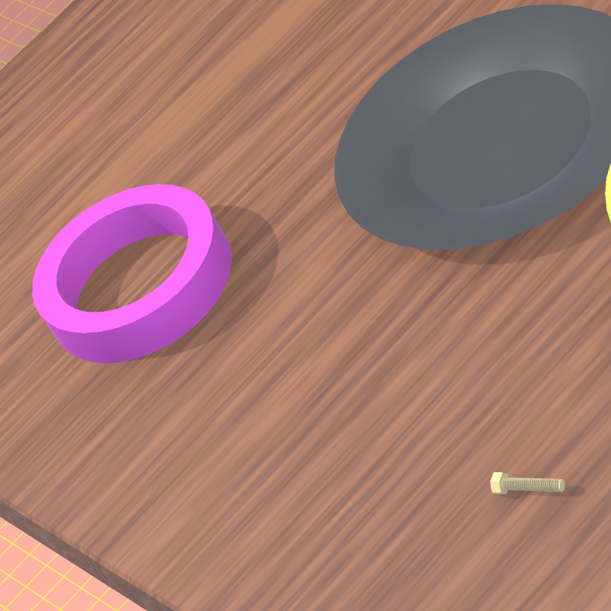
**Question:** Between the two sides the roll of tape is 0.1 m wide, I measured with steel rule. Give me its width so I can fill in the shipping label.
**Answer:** Based on your figure, 0.1 m.

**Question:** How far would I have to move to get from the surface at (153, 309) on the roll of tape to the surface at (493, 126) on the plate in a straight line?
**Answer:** It comes to 0.2 m.

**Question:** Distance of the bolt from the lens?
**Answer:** 1.22 m.

